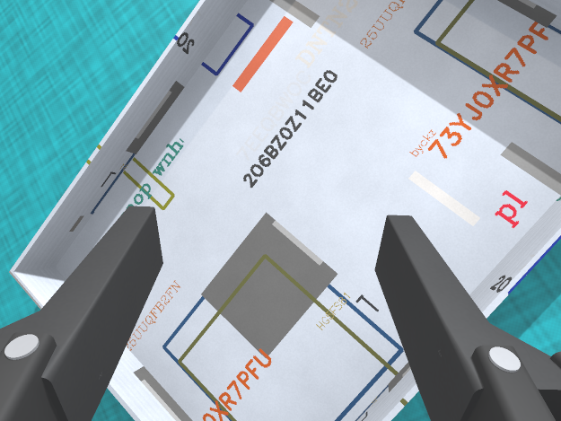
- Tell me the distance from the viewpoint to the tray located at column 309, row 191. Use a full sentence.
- The depth of the tray located at column 309, row 191 is 171 millimetres.
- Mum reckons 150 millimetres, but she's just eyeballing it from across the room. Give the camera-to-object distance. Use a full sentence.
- The distance from the camera to the tray located at column 309, row 191 is 171 millimetres.
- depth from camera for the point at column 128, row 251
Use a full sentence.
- The point at column 128, row 251 sits 86 millimetres from the camera.
